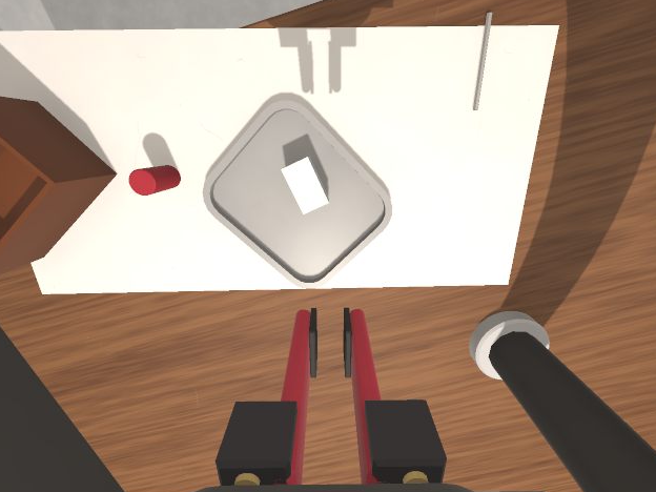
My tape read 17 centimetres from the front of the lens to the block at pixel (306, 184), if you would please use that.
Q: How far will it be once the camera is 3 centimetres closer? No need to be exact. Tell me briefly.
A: That would be 14 centimetres.
